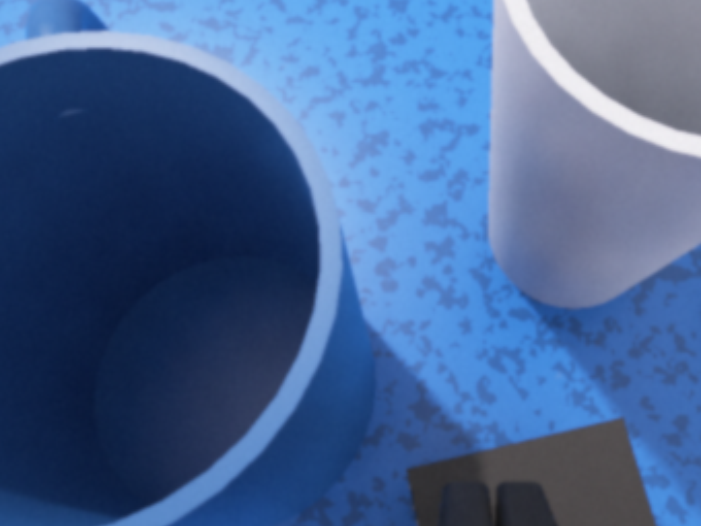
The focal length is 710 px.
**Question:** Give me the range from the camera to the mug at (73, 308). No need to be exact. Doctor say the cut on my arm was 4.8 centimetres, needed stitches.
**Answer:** about 18 centimetres

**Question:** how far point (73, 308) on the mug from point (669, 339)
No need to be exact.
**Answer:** about 16 centimetres

